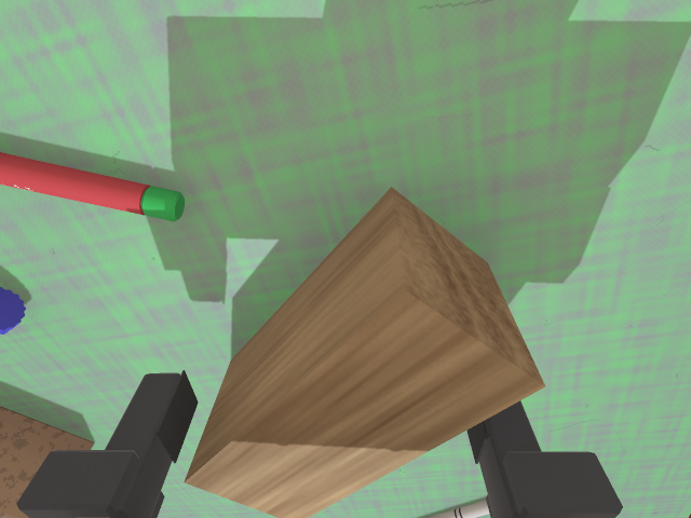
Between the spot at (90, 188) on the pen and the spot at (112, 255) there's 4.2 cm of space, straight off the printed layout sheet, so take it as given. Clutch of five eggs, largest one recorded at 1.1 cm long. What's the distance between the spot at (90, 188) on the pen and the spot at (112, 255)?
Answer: 4.2 cm
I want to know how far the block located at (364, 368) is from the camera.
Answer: About 11.2 cm
